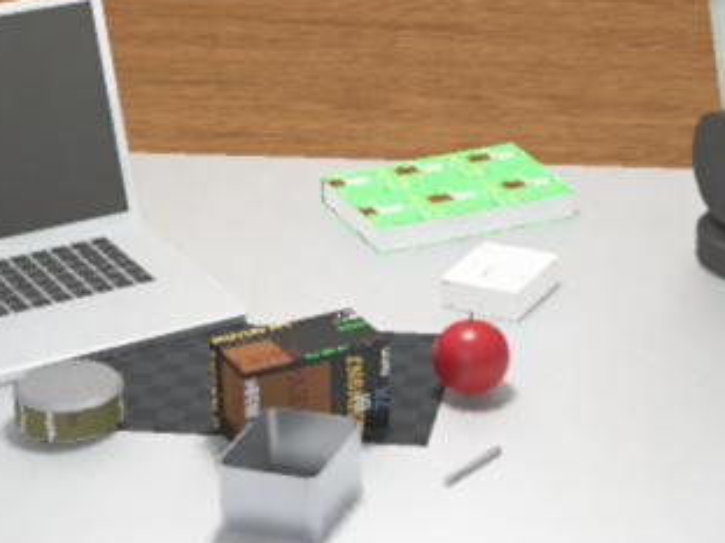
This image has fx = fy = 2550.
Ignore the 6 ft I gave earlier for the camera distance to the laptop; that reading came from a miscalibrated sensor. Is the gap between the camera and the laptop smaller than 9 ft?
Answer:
yep
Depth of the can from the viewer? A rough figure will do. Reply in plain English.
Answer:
That's 6 ft.
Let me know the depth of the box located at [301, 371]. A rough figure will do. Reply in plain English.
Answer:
6 ft, roughly.
